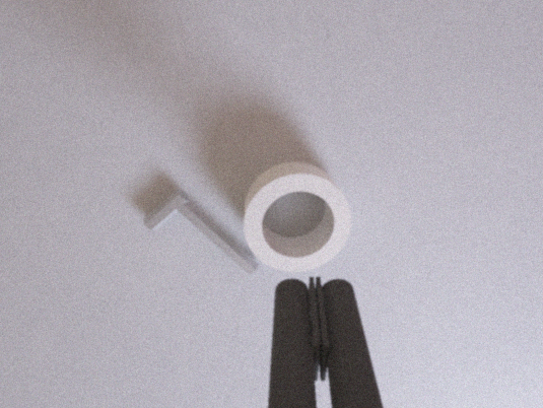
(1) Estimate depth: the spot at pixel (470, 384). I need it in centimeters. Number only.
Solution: 21.5
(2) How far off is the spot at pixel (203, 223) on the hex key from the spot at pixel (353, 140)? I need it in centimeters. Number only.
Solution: 7.9
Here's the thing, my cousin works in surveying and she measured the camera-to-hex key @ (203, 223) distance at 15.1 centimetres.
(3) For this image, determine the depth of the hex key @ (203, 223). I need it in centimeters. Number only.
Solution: 15.1
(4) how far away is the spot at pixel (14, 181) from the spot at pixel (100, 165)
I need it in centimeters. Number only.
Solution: 3.6
